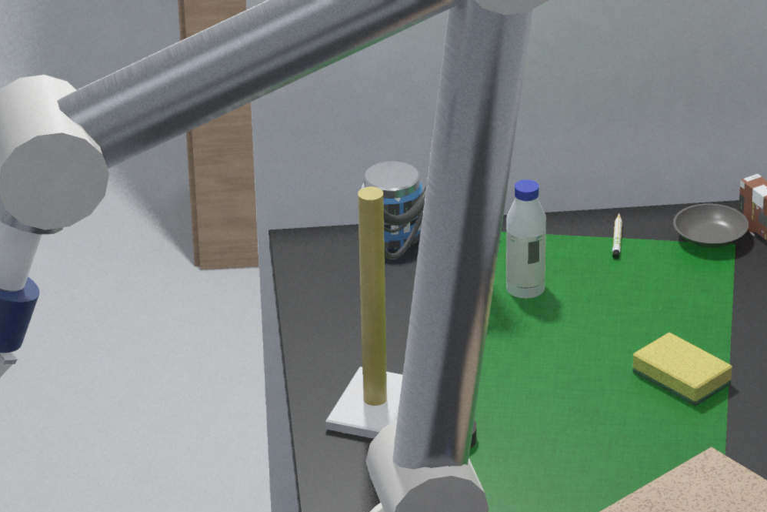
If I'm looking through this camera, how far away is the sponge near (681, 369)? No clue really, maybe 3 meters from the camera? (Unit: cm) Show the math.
Actual span ≈ 10.9 cm
Edges: (642, 348), (720, 390)
Apparent span = sqrt((720 - 642)^2 + (390 - 348)^2) = 89 px
Focal length ≈ 2920 px
Depth = focal length * actual span / apparent span = 2920 * 10.9 / 89 = 357.6 cm
